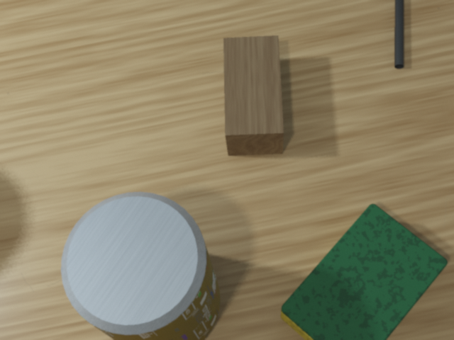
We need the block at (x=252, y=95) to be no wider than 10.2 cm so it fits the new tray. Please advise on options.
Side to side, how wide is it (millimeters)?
38
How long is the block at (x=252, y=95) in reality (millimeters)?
82
